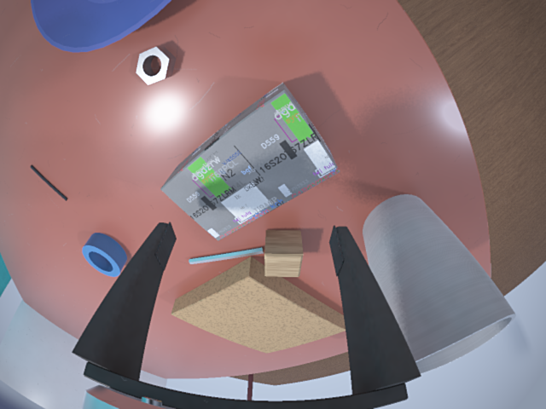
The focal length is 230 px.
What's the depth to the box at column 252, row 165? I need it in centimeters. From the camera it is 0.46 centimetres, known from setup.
I think there's been a mix-up: it looks like 11.3 centimetres, not 0.46 centimetres.
